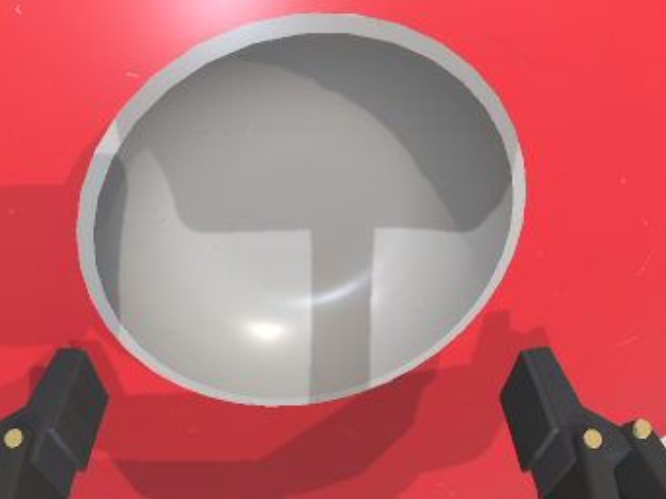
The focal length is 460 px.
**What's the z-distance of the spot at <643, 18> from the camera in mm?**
93 millimeters.

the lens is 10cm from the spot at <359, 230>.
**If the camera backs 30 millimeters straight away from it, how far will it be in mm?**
130 millimeters.

